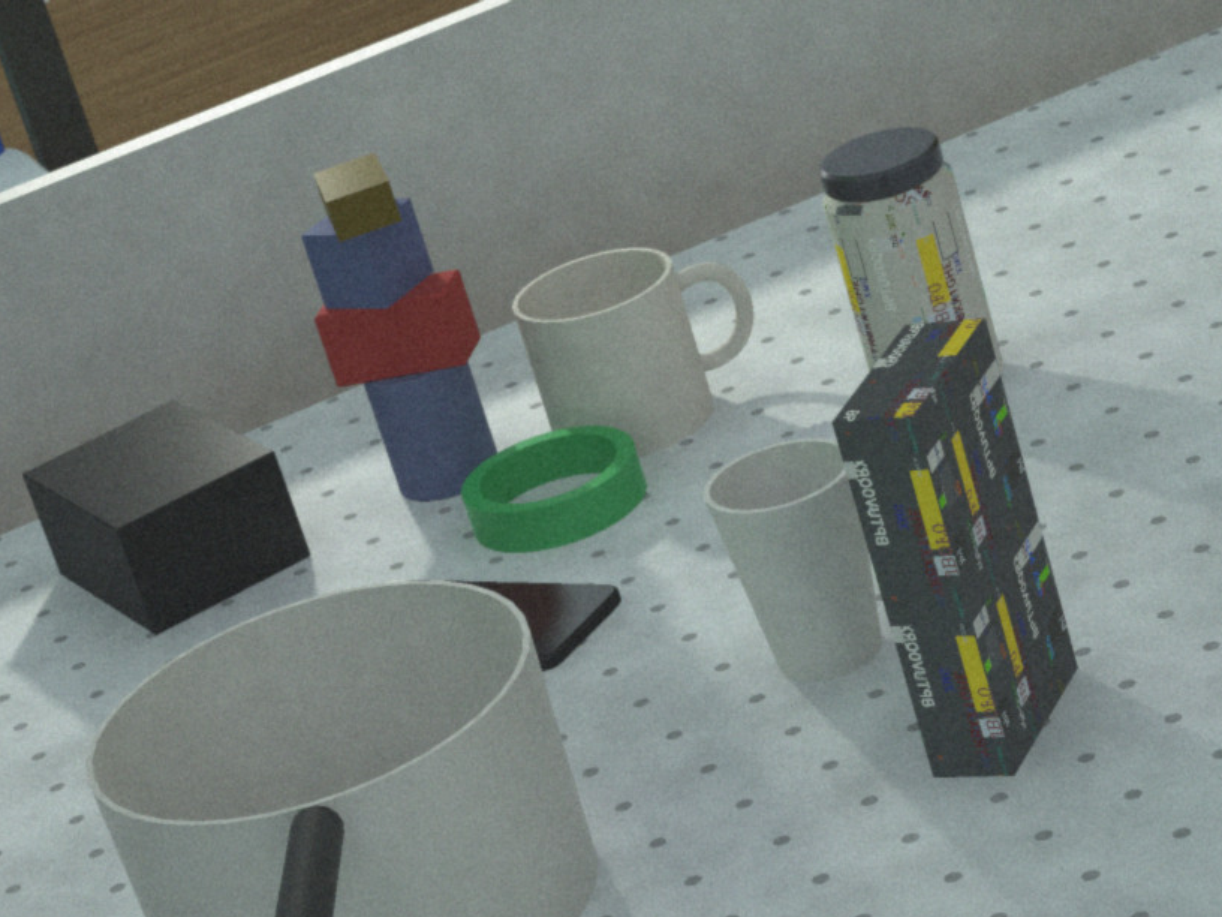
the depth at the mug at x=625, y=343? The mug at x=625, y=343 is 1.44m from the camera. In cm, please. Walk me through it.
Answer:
Distance from the camera = 144.0 cm (given)
So the depth is 144.0 cm.
